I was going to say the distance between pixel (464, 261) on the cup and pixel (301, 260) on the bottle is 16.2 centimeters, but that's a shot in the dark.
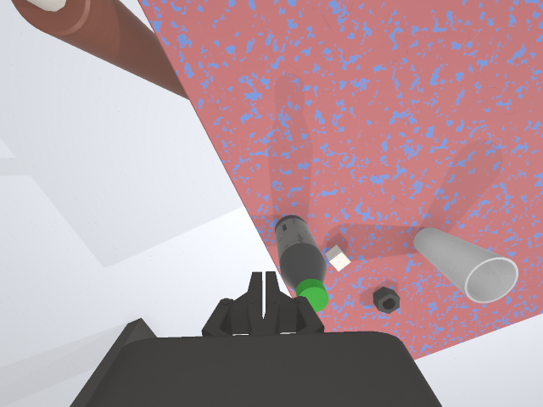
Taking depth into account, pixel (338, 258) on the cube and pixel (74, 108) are 143 centimeters apart.
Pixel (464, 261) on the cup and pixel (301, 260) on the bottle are 22 centimeters apart.
